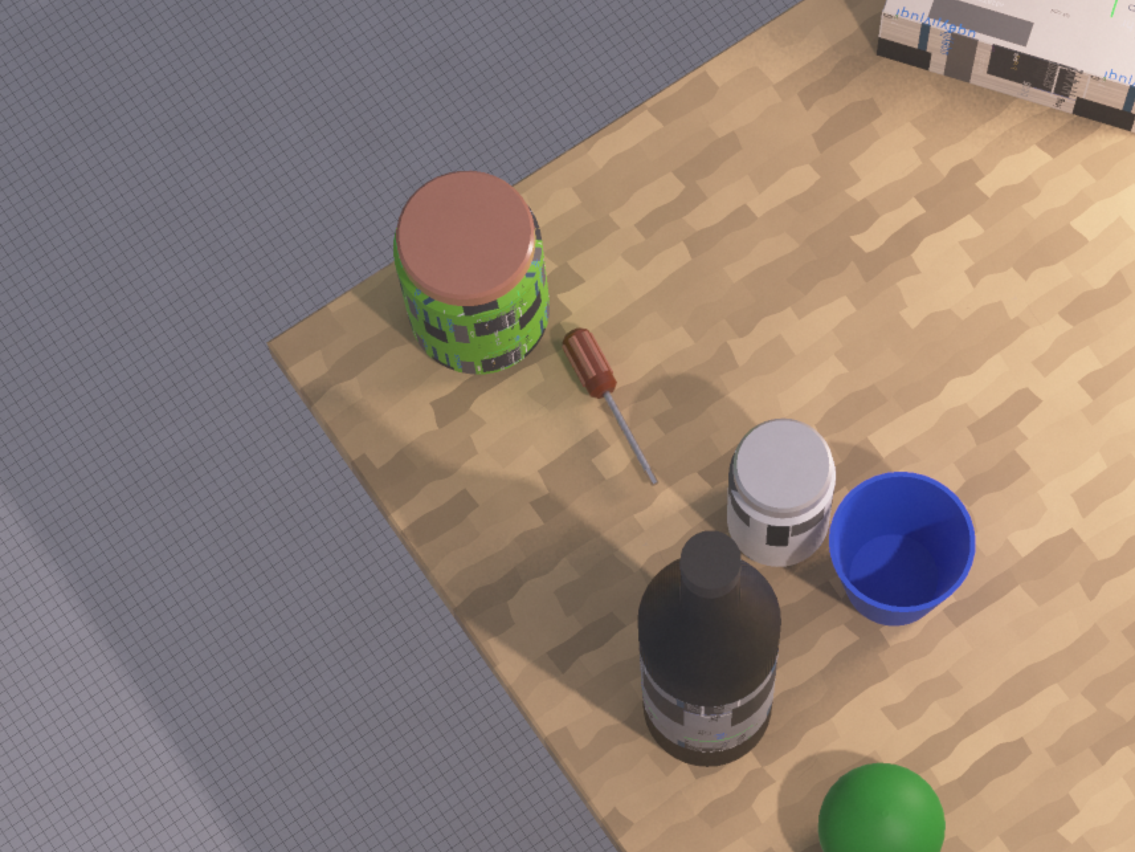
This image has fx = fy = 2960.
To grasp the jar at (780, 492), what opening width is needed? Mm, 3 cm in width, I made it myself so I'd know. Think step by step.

Actual size = 3.0 cm (as stated)
Answer: 3.0 cm
